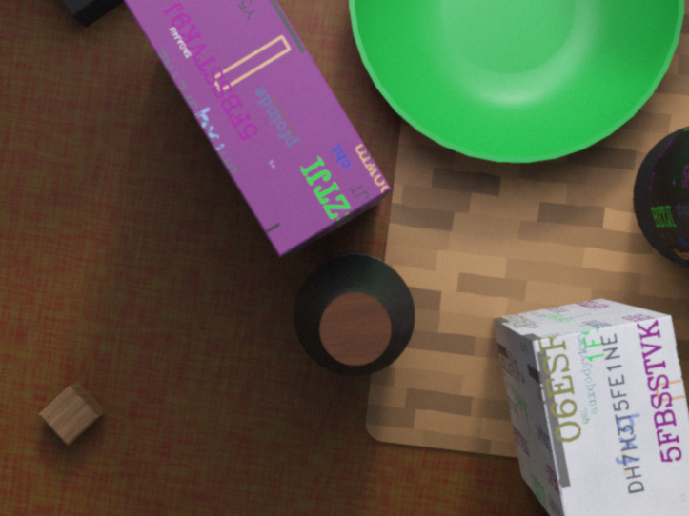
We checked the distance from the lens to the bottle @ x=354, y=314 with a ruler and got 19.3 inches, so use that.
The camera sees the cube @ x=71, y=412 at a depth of 27 inches.
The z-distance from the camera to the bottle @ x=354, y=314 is 19.3 inches.
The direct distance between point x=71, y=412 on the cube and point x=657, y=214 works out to 13 inches.
